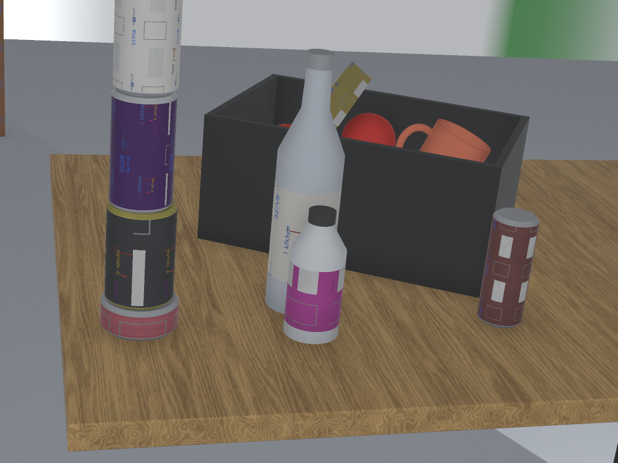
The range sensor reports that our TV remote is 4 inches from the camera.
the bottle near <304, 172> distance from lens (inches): 47.1
